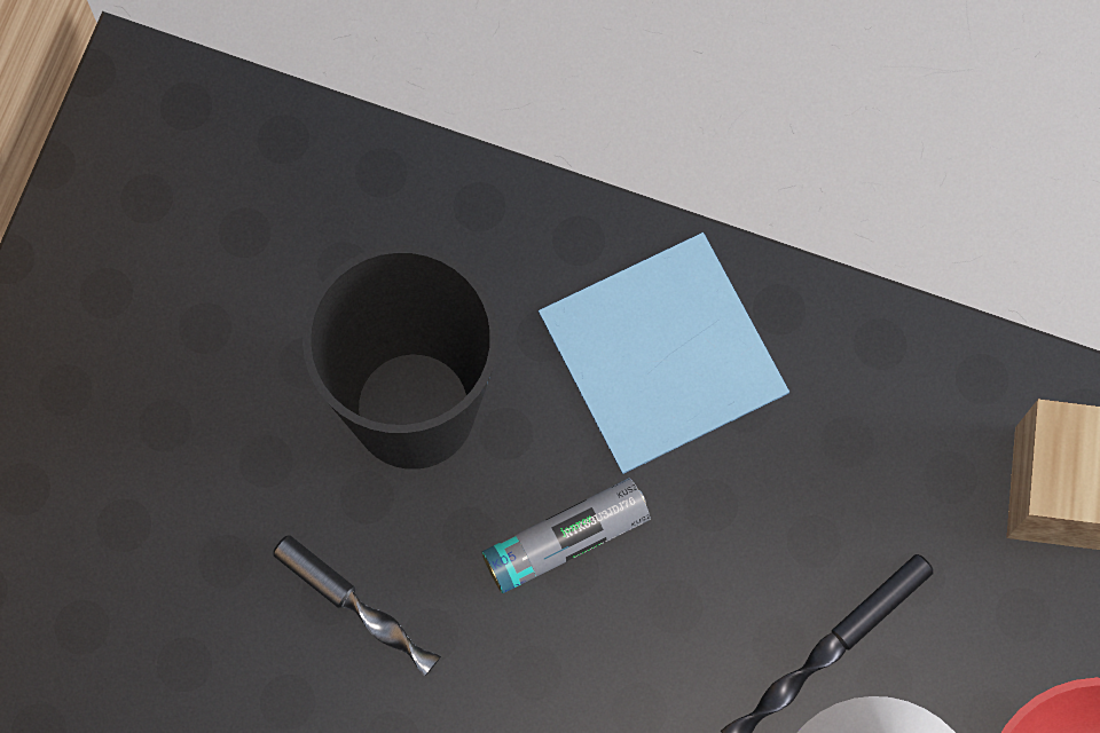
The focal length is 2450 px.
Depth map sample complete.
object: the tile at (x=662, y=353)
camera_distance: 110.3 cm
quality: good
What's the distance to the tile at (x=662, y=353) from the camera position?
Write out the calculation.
Distance ≈ 110.3 cm (as stated)
Answer: 110.3 cm
